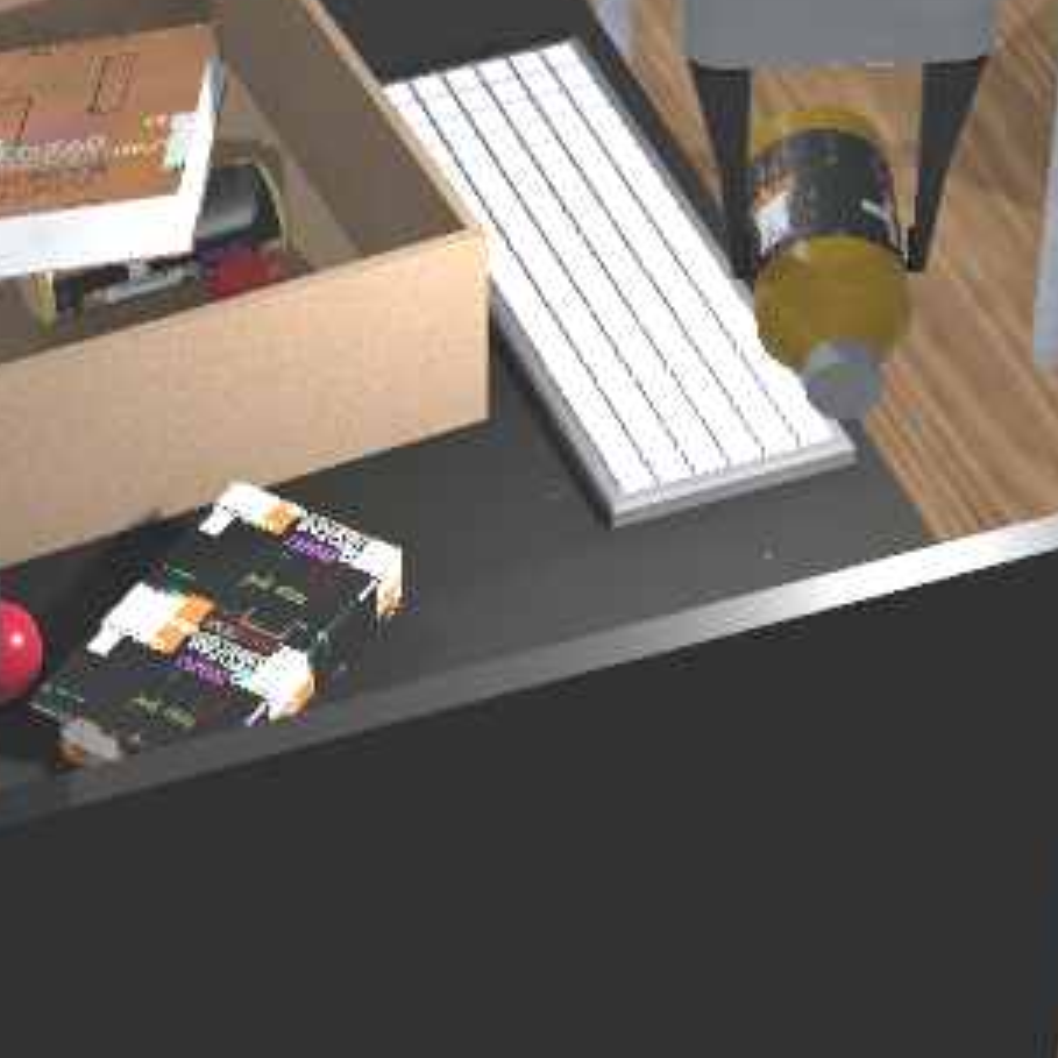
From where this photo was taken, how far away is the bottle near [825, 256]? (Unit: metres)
1.85 m
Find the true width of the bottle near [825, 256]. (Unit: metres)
0.06 m
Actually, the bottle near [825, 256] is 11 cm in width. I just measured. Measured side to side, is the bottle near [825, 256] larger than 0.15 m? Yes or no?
no
